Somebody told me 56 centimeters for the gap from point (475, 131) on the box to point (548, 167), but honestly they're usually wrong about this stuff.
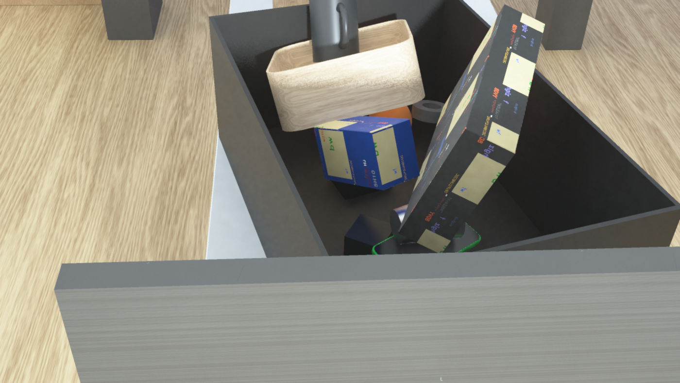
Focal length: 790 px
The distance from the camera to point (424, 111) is 126.4 centimeters.
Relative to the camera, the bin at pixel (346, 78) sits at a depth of 105.6 centimeters.
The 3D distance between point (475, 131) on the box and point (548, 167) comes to 32 centimeters.
